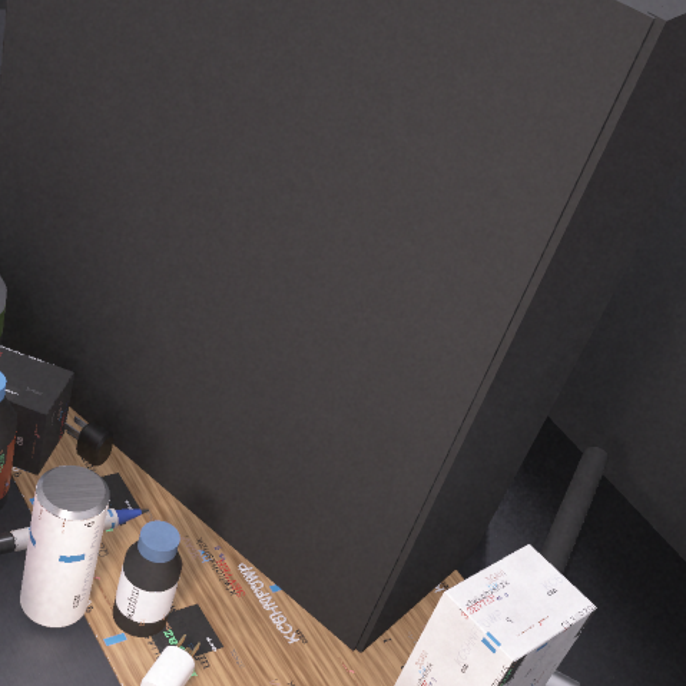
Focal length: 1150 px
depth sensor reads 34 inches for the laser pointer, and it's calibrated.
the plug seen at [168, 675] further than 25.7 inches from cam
Yes
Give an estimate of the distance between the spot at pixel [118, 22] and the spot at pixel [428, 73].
It comes to 10.5 inches.
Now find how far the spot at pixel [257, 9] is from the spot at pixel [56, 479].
Close to 13.8 inches.
